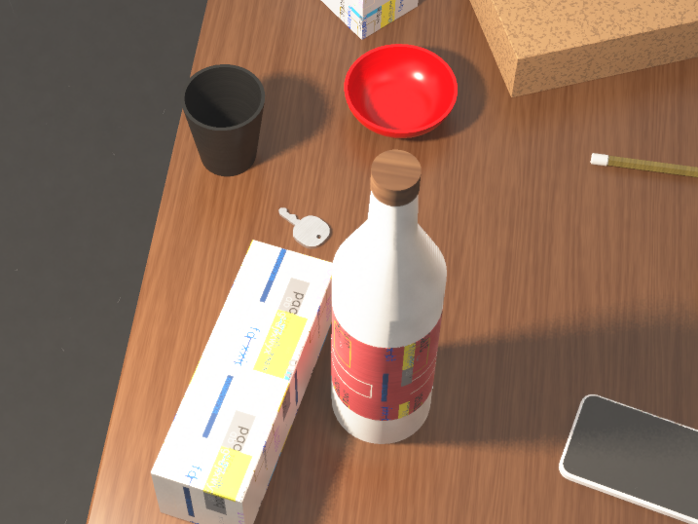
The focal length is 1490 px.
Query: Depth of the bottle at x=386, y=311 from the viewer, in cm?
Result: approx. 96.2 centimeters
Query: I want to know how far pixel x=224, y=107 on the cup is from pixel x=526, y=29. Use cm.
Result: approx. 26.6 centimeters
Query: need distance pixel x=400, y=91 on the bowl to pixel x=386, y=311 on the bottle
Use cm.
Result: approx. 38.3 centimeters
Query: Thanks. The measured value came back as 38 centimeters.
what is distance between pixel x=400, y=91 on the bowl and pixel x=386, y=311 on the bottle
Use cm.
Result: 38 centimeters
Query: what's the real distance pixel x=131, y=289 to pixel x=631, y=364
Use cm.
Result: approx. 94.8 centimeters
